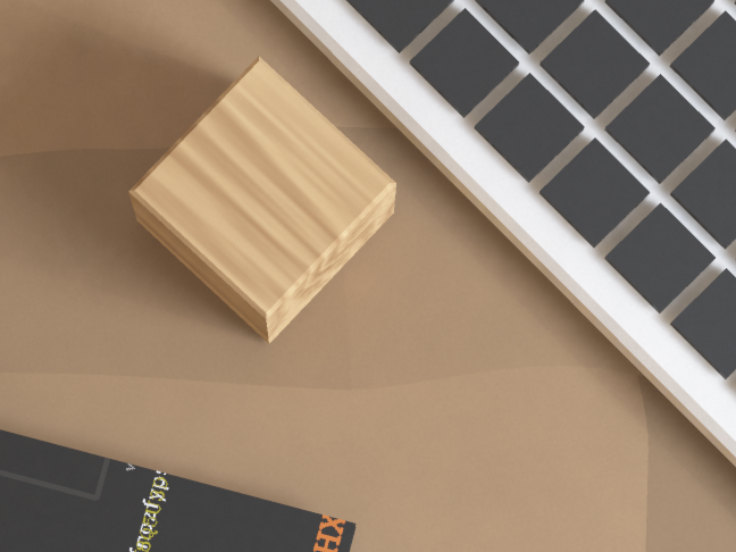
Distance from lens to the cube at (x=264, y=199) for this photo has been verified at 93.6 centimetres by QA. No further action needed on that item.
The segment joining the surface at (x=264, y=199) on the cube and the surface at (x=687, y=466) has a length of 12.3 centimetres.
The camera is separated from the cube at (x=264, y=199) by 93.6 centimetres.
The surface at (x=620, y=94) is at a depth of 96.8 centimetres.
